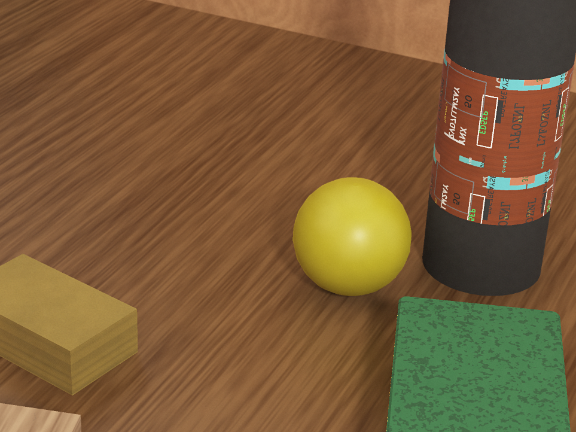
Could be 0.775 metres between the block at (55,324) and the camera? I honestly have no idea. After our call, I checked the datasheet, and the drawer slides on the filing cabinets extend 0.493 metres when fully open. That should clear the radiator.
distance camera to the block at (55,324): 0.582 metres
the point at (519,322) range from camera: 0.586 metres
